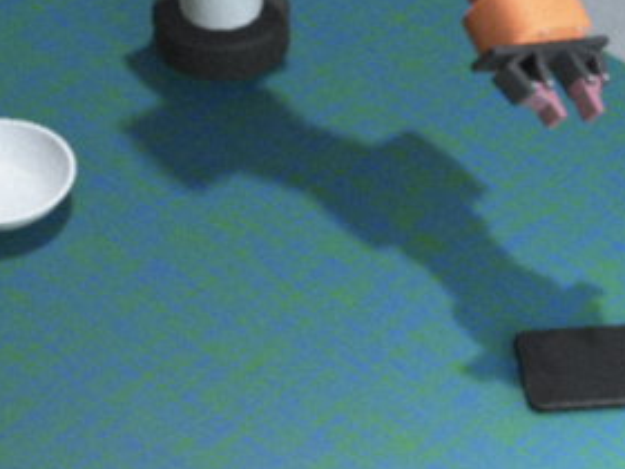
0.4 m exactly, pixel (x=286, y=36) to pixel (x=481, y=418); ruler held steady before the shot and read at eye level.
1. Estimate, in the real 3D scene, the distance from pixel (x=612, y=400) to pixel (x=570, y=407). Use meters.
0.03 m
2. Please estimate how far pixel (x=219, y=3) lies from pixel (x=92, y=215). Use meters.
0.2 m
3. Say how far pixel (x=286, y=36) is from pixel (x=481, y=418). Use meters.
0.4 m
